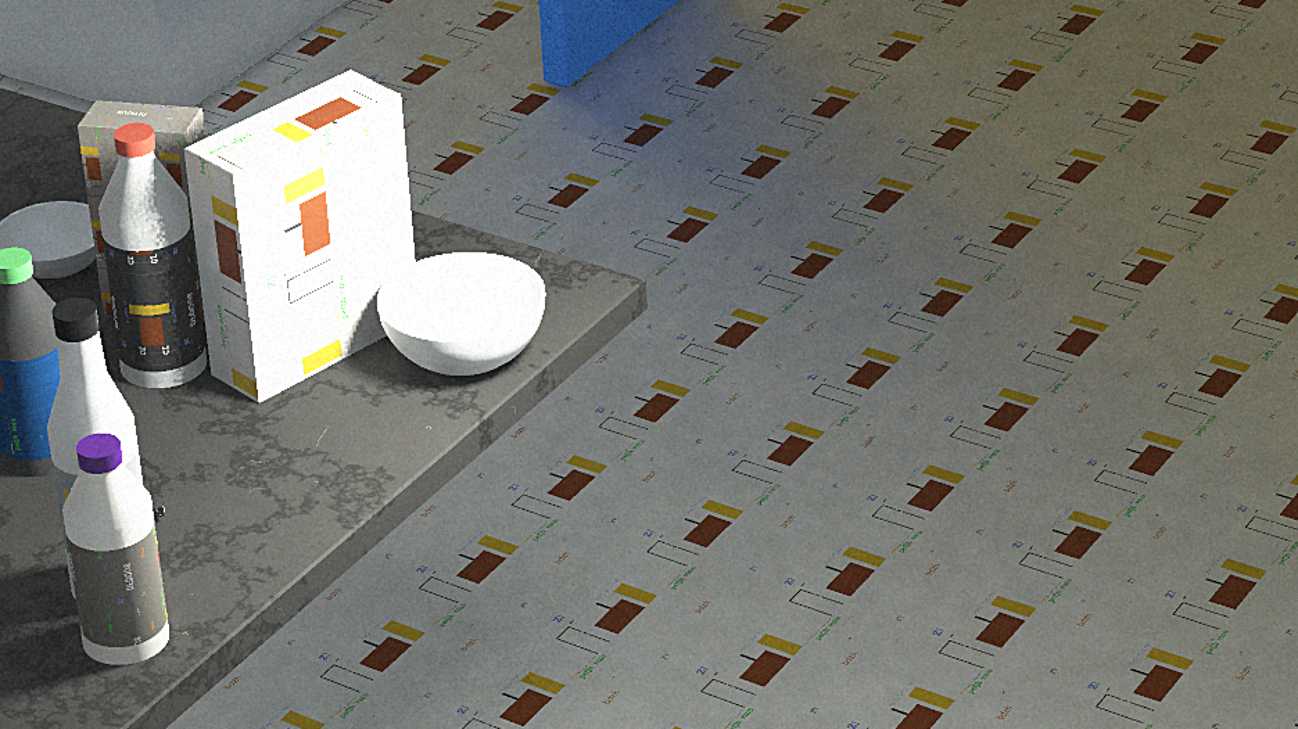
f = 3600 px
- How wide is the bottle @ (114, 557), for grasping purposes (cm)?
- About 6 cm
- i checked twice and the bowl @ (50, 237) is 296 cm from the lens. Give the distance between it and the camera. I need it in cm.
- 296 cm
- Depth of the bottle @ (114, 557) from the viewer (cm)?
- About 242 cm
